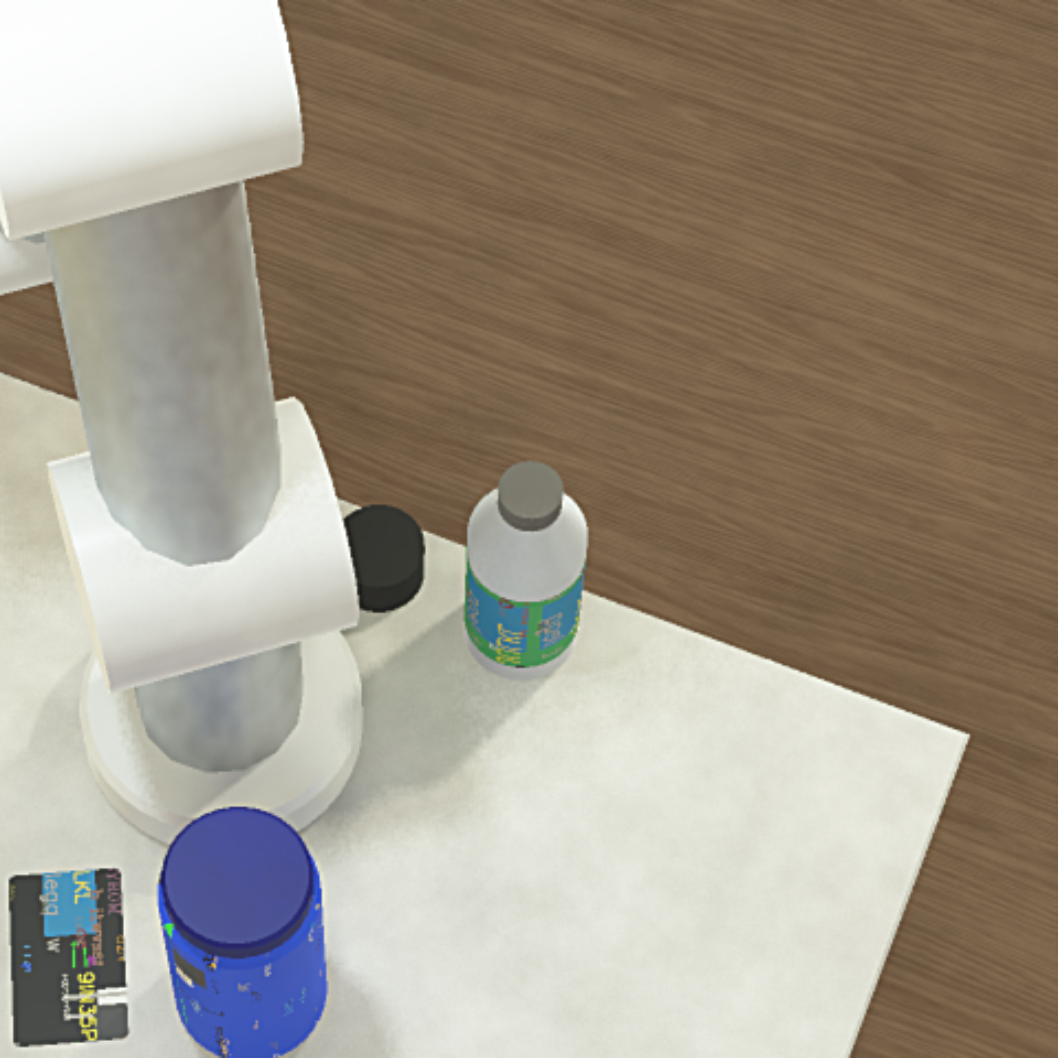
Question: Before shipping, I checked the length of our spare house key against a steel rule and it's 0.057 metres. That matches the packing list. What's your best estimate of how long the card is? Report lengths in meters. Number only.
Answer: 0.08

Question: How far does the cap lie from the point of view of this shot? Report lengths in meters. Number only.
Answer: 1.62

